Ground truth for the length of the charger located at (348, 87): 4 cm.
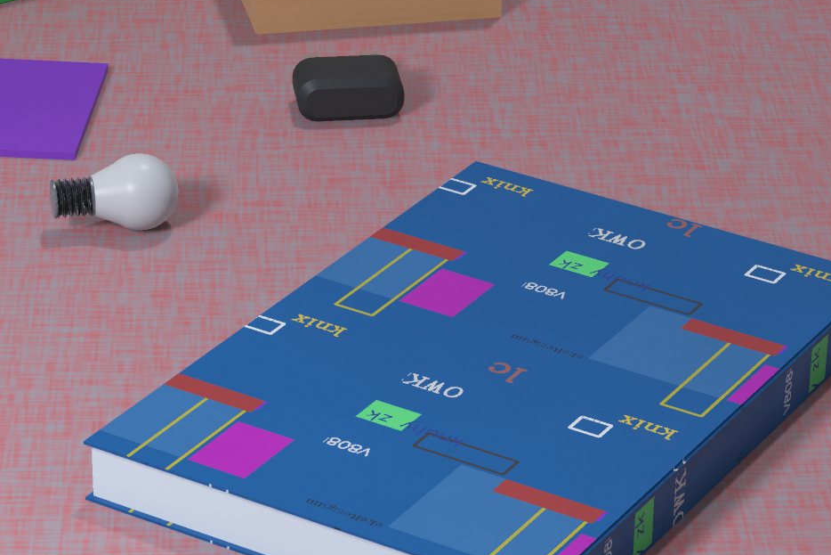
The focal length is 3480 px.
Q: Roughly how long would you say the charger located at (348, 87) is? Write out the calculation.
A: Physical size = 4.0 cm (from the question)
So the length is 4.0 cm.
